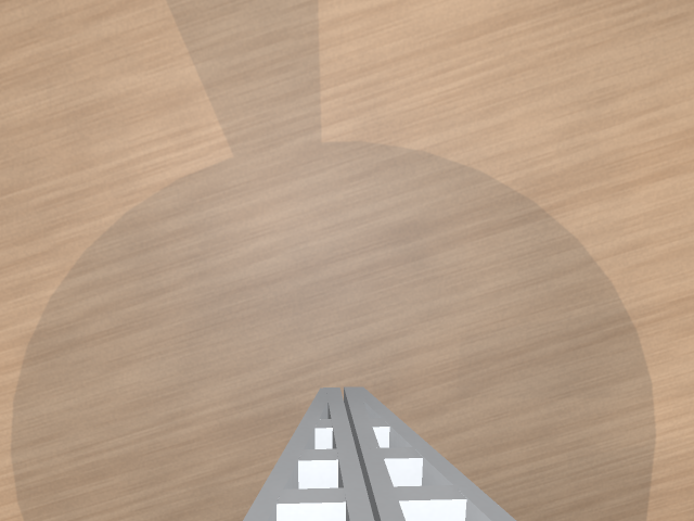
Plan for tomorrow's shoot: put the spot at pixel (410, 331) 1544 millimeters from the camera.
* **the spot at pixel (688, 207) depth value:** 132 millimeters
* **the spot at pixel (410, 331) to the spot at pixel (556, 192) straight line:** 46 millimeters
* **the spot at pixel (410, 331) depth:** 132 millimeters
